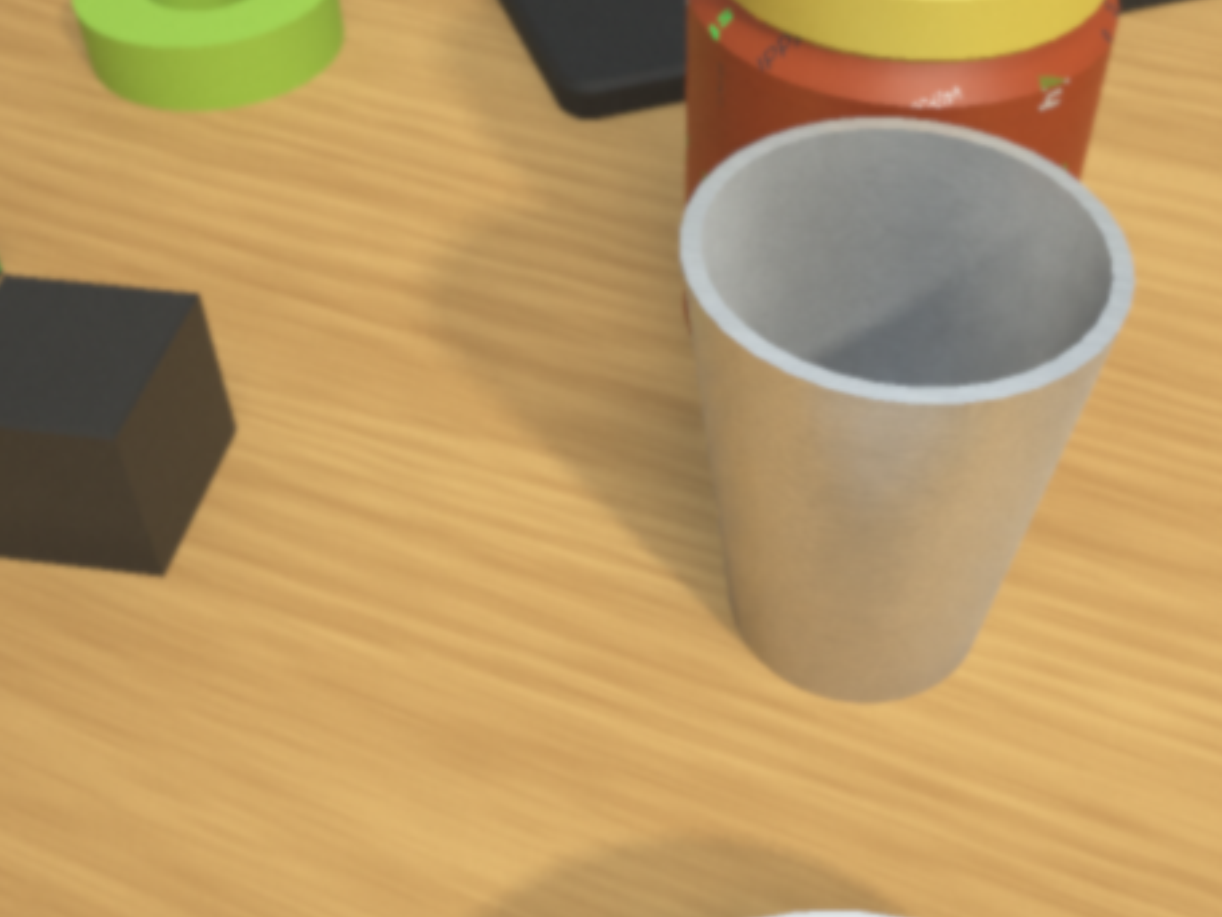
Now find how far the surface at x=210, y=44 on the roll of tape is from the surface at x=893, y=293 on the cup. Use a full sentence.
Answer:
Measured point to point, the surface at x=893, y=293 on the cup and the surface at x=210, y=44 on the roll of tape are 20.5 centimetres apart.
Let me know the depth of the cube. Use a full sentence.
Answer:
Along the camera's viewing axis, the cube is 24.6 centimetres out.
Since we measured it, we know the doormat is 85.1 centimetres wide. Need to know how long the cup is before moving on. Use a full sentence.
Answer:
The overall length of the cup works out to 9.3 centimetres.
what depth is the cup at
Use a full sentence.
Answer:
The z-distance from the camera to the cup is 25.4 centimetres.
